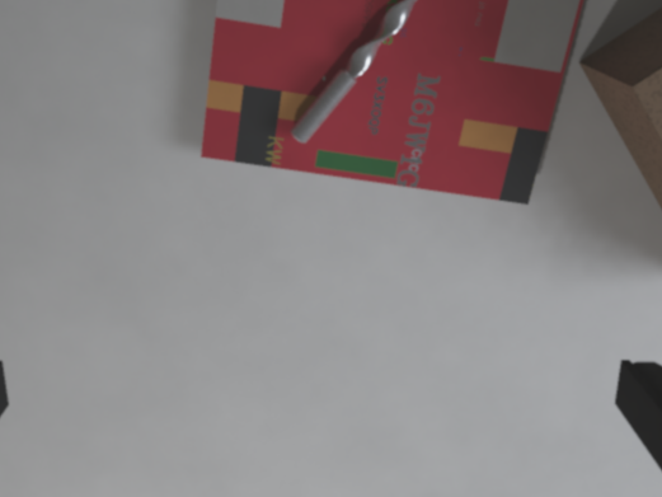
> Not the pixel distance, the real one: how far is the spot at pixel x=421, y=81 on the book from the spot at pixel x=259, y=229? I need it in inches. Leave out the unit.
5
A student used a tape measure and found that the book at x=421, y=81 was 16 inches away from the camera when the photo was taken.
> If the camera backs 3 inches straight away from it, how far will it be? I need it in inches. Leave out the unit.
19
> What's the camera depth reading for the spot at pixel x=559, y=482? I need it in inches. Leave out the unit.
21
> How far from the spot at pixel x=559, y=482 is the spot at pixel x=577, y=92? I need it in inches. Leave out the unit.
11
